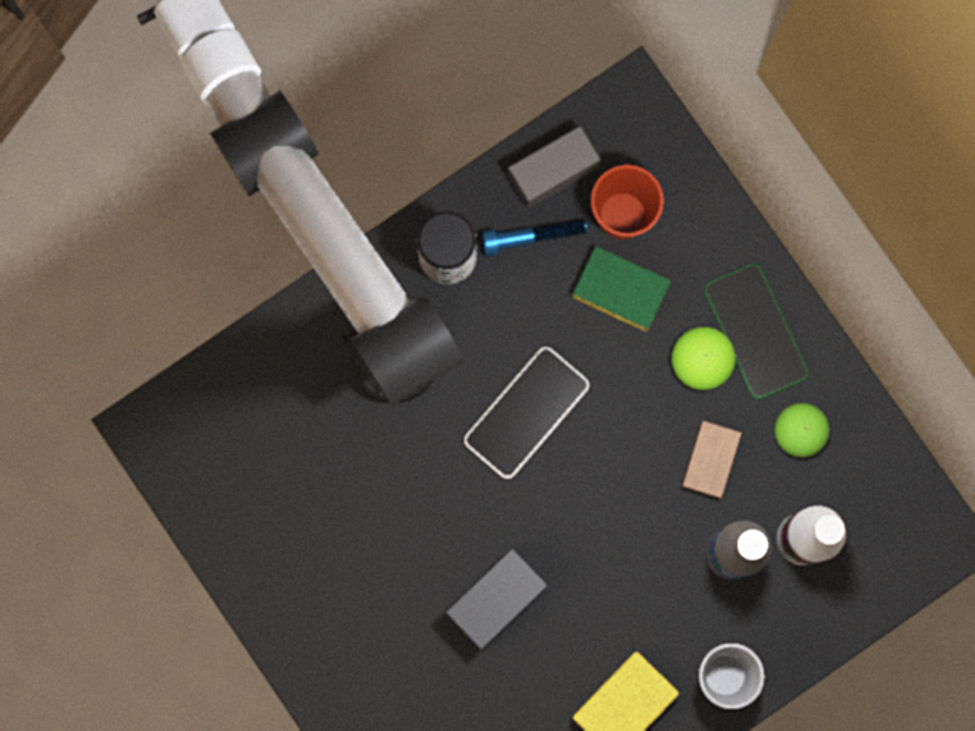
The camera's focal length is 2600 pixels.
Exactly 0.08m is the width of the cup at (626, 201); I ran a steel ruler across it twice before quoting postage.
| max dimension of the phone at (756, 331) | 0.14m |
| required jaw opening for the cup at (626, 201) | 0.08m |
